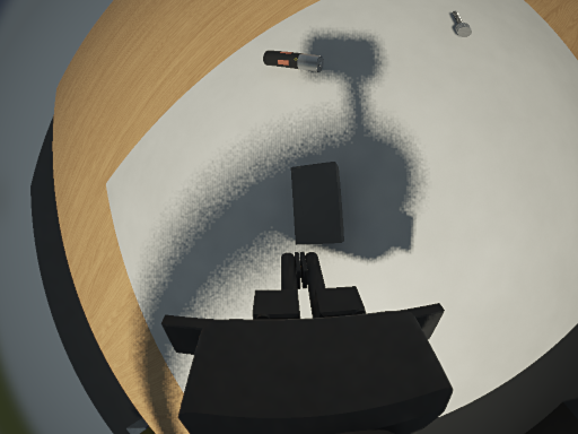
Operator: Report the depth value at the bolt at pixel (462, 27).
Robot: 115 mm.
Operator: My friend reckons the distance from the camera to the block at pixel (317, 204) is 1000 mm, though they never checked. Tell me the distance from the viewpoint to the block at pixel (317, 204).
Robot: 151 mm.
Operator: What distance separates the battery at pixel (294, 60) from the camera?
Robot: 162 mm.
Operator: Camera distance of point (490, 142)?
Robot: 124 mm.
